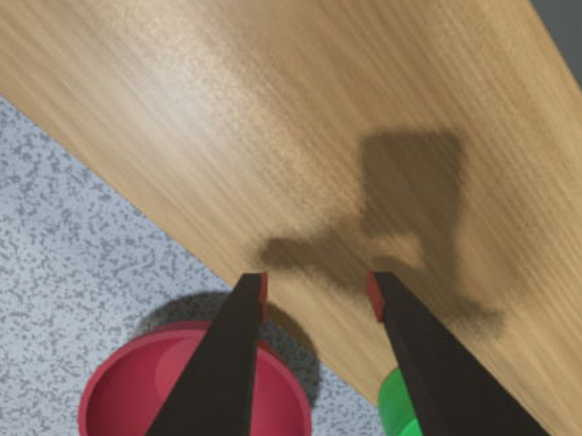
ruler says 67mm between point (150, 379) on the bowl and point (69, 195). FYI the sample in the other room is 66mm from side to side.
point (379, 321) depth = 96mm
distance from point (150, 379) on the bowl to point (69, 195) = 67mm
